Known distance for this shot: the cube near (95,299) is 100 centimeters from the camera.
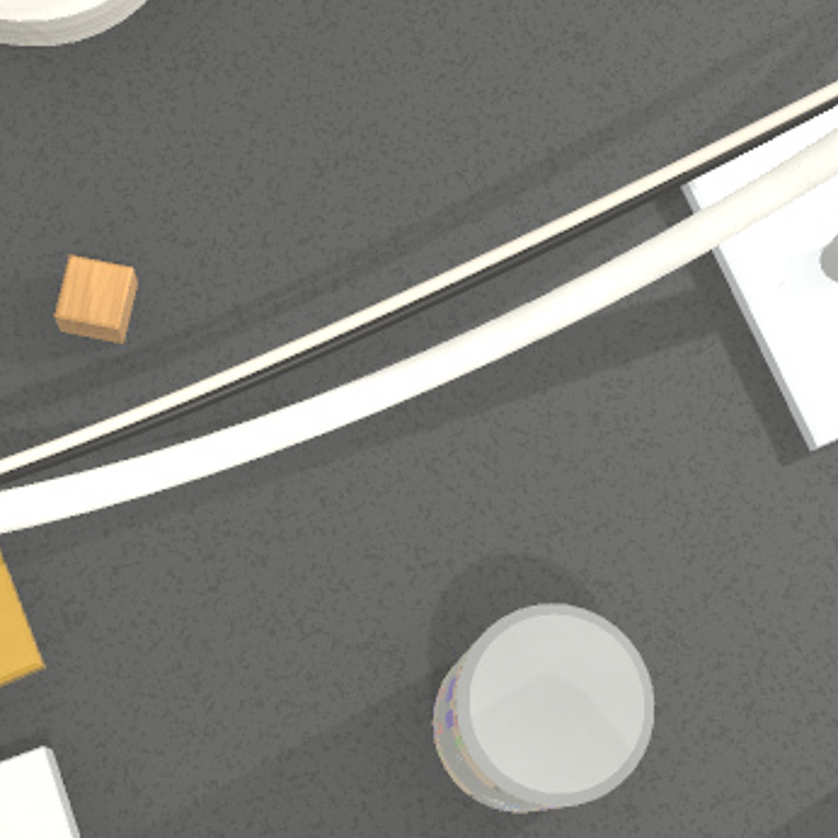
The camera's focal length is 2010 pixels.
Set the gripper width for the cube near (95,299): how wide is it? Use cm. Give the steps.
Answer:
Distance from the camera ≈ 100.0 cm (as stated)
Edges: (62, 291), (131, 307)
Apparent size = √((131 − 62)² + (307 − 291)²) = 71 px
Actual size = distance from the camera × apparent size ÷ focal length = 100.0 × 71 ÷ 2010 = 3.5 cm
